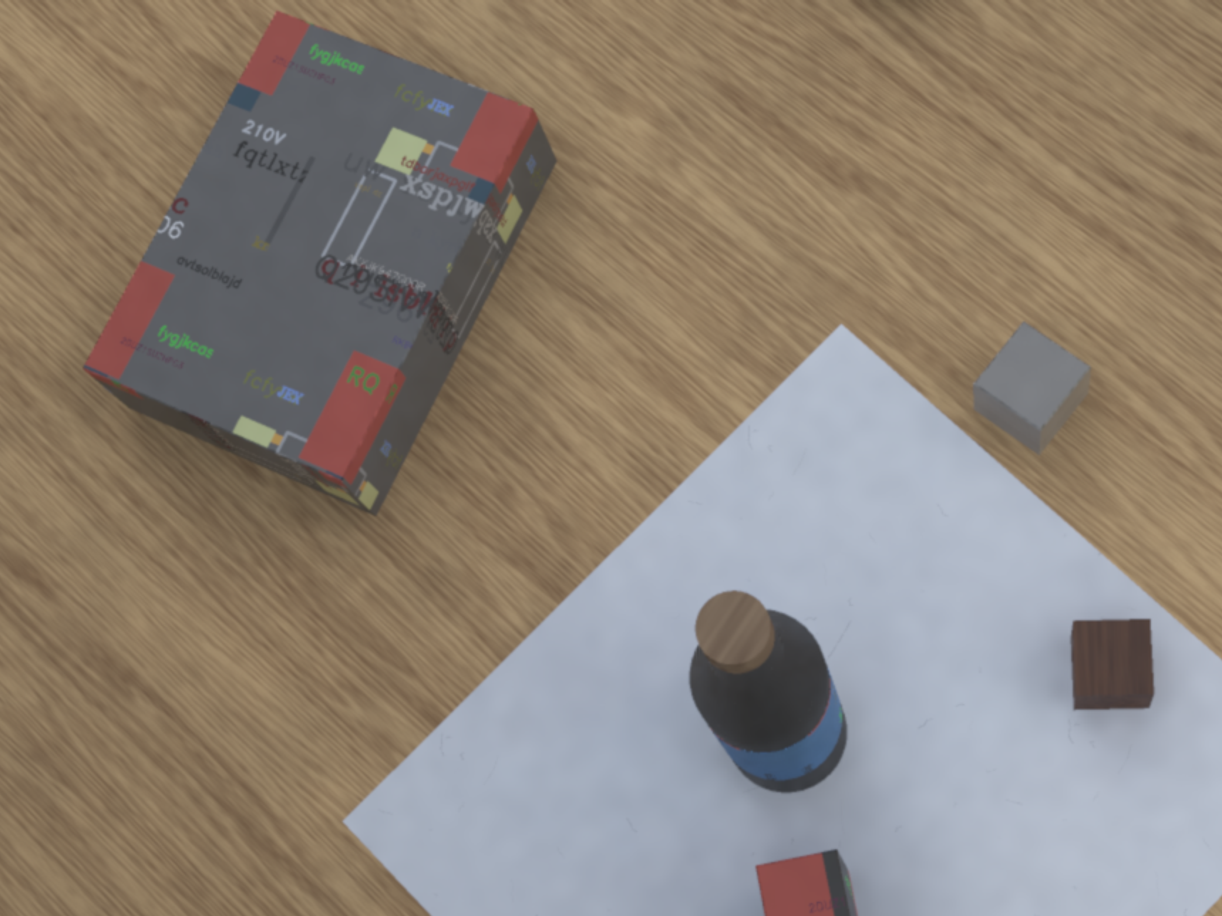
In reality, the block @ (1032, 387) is 2 inches wide.
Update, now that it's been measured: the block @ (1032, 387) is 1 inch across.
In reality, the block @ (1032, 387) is 1 inch wide.
